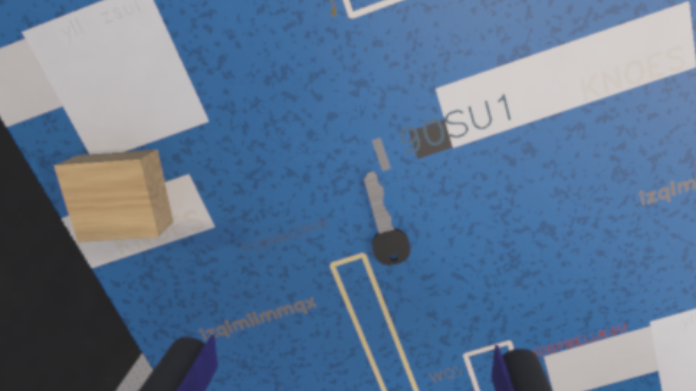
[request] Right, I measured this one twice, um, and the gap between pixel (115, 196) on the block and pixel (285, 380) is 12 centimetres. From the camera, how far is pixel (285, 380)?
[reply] 25 centimetres
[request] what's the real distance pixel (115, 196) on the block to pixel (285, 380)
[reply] 12 centimetres
